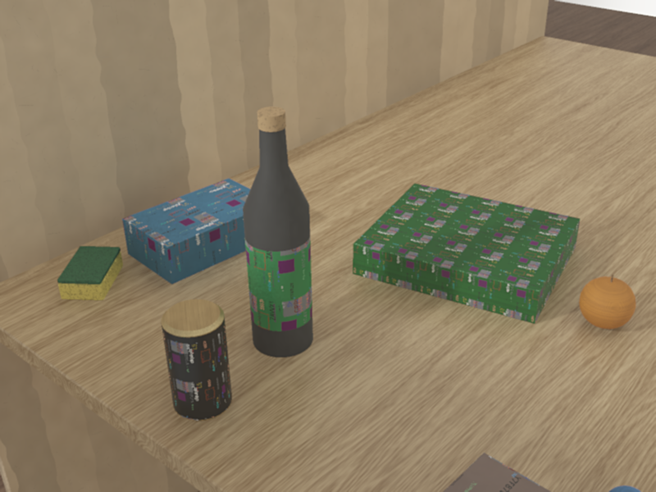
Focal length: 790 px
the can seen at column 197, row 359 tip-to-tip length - 13cm.
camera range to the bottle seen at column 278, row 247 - 89cm.
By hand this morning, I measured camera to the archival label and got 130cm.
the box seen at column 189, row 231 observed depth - 111cm.
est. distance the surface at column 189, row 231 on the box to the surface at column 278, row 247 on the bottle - 27cm.
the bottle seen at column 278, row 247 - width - 7cm.
